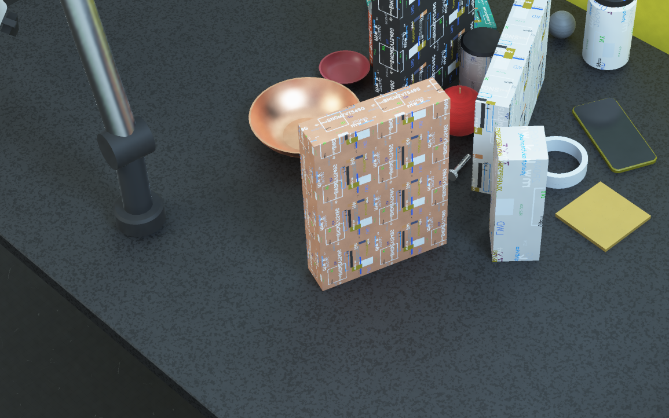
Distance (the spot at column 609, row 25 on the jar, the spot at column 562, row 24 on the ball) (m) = 0.12
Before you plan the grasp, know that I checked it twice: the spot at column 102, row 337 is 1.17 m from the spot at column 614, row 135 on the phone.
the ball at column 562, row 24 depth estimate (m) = 2.49
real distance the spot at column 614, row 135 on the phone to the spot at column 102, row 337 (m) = 1.17
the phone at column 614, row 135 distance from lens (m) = 2.34
